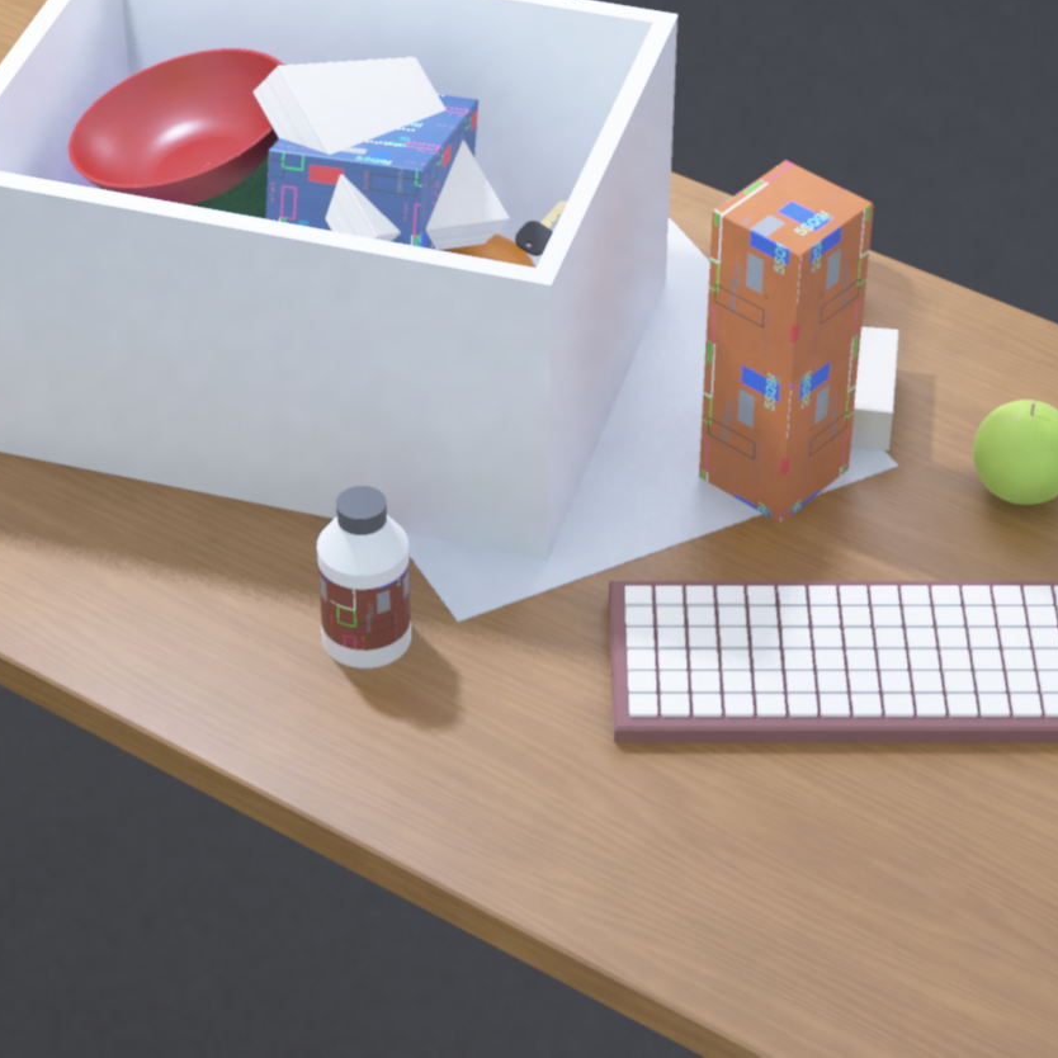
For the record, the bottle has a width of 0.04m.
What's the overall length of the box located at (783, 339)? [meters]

0.17

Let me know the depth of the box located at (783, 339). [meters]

1.46

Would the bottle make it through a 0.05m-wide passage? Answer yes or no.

Yes.

